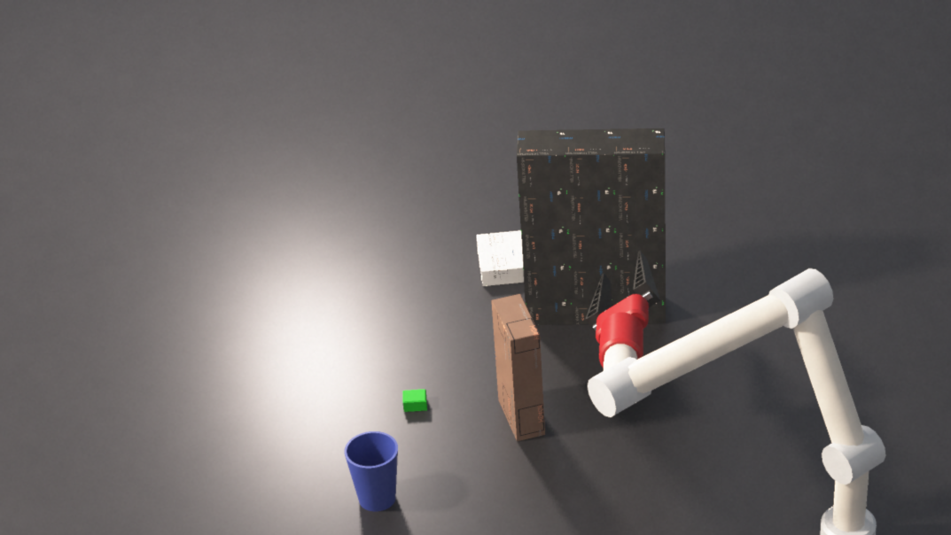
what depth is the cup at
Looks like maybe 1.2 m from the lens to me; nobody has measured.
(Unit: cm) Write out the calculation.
Real size ≈ 10.1 cm
Edge pixels: (370, 431), (370, 510)
Size in pixels = 510 - 431 = 79 px
Focal length ≈ 2140 px
Distance = focal length * real size / size in pixels = 2140 * 10.1 / 79 = 273.6 cm
